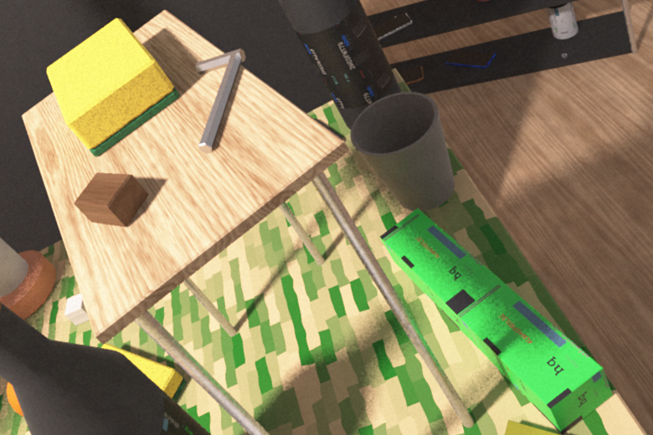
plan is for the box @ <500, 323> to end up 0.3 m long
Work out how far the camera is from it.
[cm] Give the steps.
Real size ~ 20.3 cm
Edge pixels: (404, 218), (591, 411)
Size in the image = sqrt((591 - 404)**2 + (411 - 218)**2) = 269 px
Focal length ~ 660 px
Distance = focal length * real size / size in the image = 660 * 20.3 / 269 = 49.8 cm
